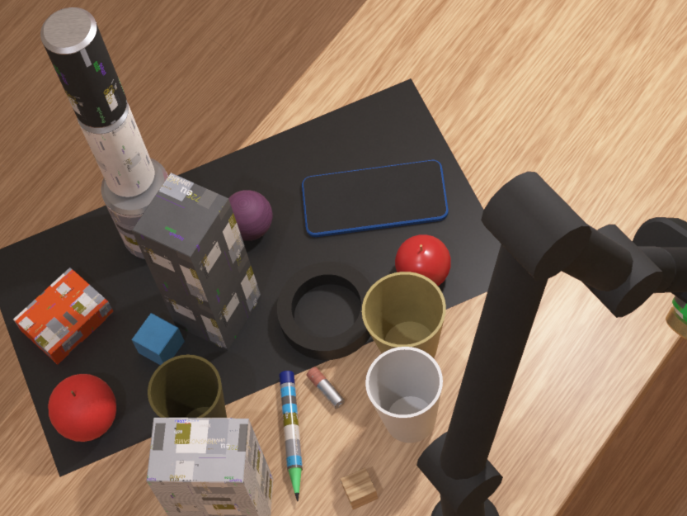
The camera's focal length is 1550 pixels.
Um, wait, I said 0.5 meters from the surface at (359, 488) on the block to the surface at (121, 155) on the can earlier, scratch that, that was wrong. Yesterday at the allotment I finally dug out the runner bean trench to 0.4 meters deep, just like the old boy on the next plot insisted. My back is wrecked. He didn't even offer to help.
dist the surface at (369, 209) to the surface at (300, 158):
0.1 meters.
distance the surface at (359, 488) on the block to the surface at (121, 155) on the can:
0.4 meters.
